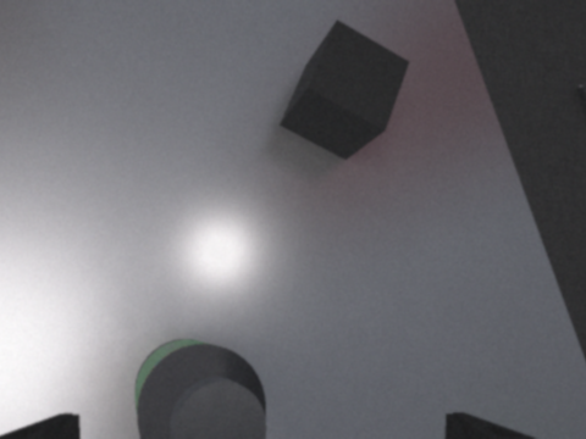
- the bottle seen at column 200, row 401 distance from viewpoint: 14 centimetres
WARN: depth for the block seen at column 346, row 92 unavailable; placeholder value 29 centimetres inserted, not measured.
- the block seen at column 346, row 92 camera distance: 26 centimetres
